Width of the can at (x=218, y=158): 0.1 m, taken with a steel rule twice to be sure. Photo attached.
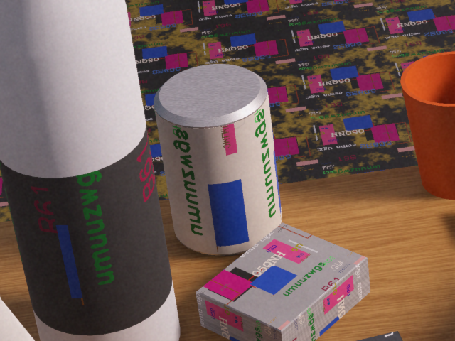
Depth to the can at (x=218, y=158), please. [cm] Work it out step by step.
True span = 10.0 cm (from the question)
Endpoints: (163, 166), (274, 153)
Span in the image = sqrt((274 - 163)^2 + (166 - 153)^2) = 112 px
Focal length: about 1570 px
Distance from the camera = focal length * true span / span in the image = 1570 * 10.0 / 112 = 140.2 cm
